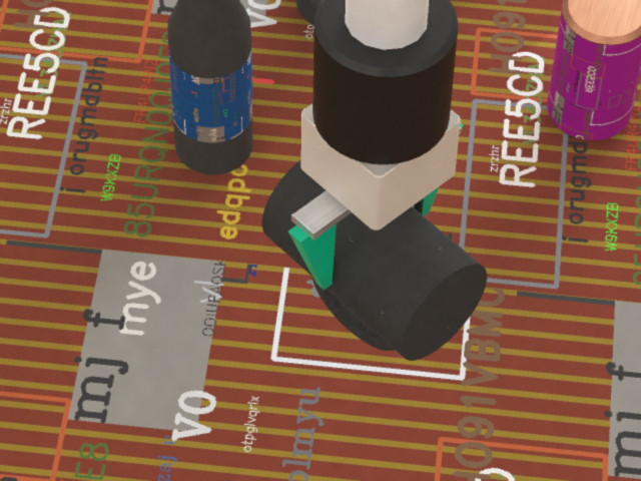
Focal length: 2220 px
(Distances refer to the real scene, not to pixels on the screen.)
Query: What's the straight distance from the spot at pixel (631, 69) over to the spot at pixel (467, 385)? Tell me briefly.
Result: About 27 centimetres apart.
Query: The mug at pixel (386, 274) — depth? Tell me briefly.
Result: Somewhere near 117.7 centimetres.
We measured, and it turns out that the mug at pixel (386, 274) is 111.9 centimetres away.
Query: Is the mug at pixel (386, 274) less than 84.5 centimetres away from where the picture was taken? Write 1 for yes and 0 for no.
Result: 0
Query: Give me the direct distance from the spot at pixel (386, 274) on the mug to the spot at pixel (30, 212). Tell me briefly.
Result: 52.4 centimetres
